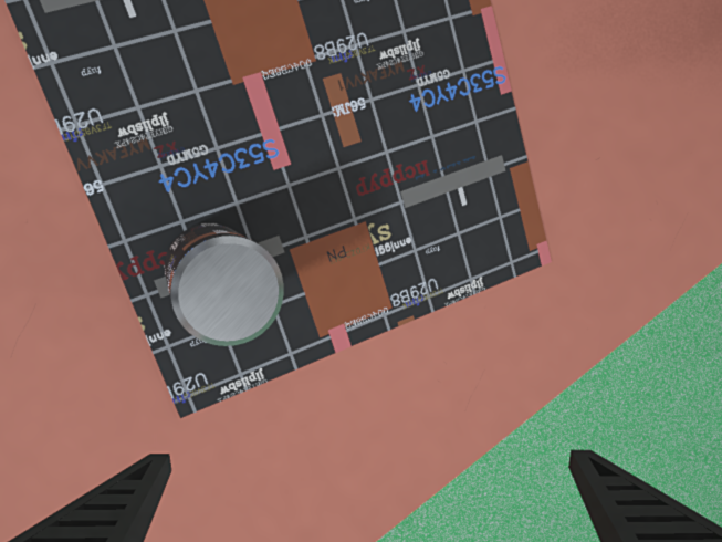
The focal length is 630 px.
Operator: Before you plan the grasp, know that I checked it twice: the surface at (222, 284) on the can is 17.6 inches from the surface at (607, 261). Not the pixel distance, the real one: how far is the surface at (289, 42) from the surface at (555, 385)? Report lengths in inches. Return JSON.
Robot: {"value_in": 17.4}
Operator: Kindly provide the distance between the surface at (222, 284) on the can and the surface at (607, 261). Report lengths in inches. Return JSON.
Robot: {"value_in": 17.6}
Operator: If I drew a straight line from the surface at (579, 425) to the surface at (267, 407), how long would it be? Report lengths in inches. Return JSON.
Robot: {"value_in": 50.9}
